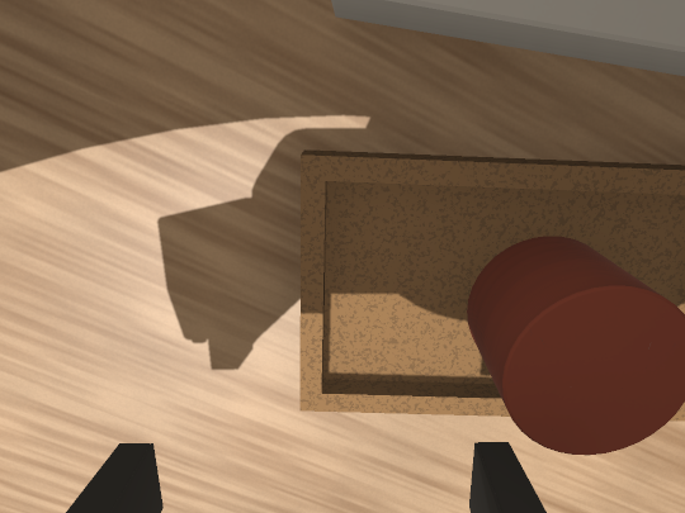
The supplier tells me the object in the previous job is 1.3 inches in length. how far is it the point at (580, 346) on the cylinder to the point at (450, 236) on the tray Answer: approximately 1.9 inches
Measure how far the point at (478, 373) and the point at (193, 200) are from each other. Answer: approximately 4.1 inches
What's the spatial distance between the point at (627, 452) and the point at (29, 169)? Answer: approximately 8.4 inches
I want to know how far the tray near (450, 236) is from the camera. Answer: approximately 5.7 inches
